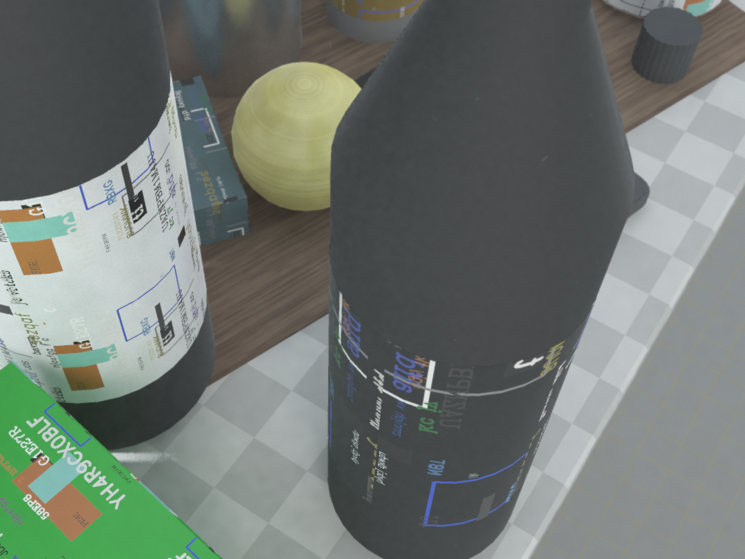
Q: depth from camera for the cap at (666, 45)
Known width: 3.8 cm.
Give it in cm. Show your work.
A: Real span ≈ 3.8 cm (your figure)
Edges: (638, 36), (694, 54)
Span in pixels = √((694 - 638)² + (54 - 36)²) = 59 px
Focal length ≈ 1010 px
Depth = focal length × real span / span in pixels = 1010 × 3.8 / 59 = 65.1 cm
